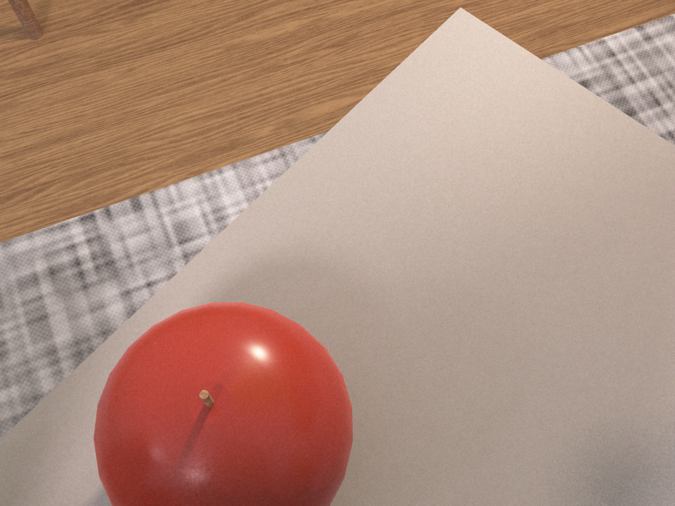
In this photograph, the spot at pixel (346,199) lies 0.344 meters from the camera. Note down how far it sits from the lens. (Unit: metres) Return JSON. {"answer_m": 0.344}
